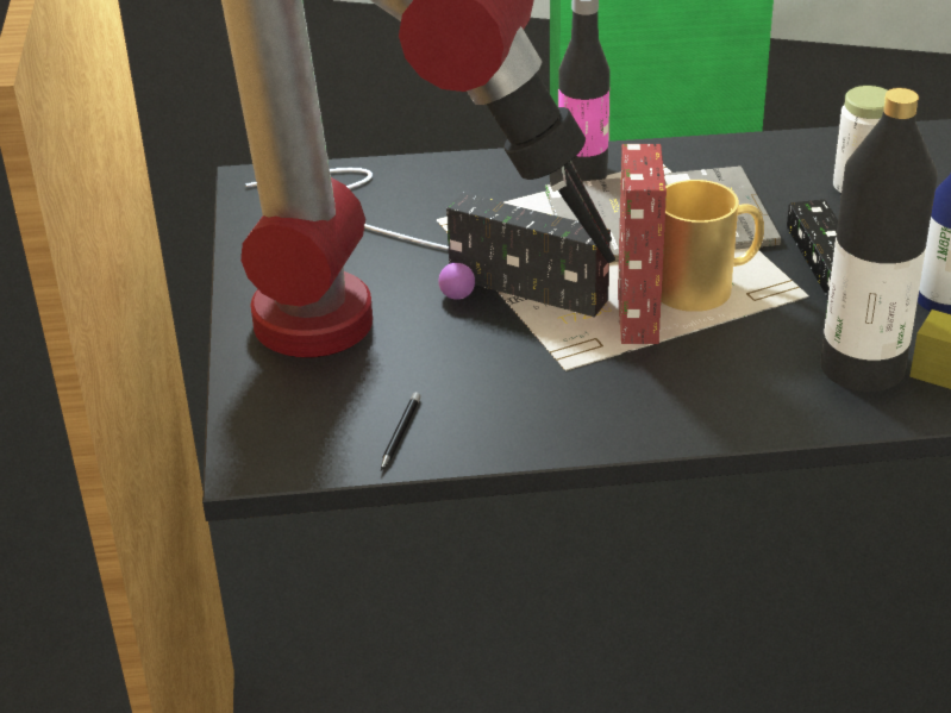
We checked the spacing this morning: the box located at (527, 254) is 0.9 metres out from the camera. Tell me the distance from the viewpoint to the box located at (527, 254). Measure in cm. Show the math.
Depth = 90.0 cm (given)
Answer: 90.0 cm
